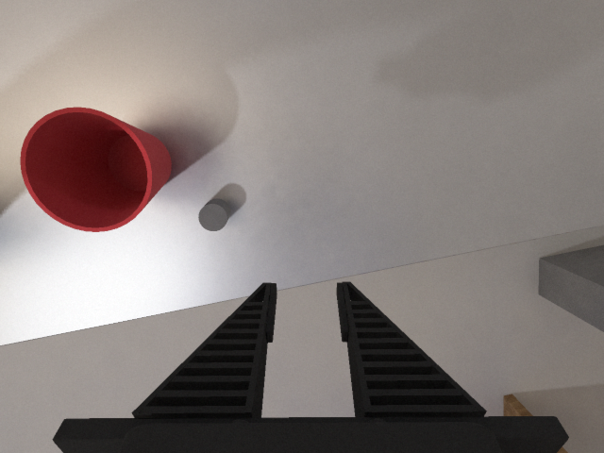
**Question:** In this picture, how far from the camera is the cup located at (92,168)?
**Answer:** About 27.8 cm from the camera.

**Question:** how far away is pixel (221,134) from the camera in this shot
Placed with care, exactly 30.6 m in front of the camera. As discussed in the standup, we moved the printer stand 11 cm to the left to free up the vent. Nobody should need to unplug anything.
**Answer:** 30.6 m can't be right. It looks like about 30.6 cm.

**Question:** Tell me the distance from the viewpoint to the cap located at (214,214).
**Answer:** It's about 29.7 cm away.

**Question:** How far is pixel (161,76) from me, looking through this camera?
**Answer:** Roughly 29 cm from the viewpoint.

